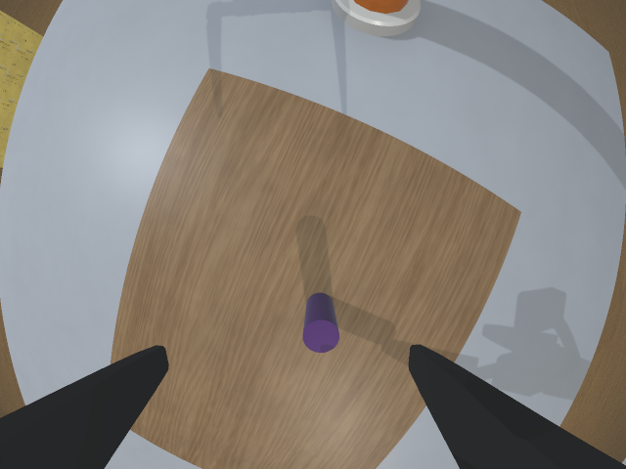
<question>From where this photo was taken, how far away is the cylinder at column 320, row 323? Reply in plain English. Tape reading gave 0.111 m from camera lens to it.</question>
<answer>0.111 m, going by the figure you gave.</answer>
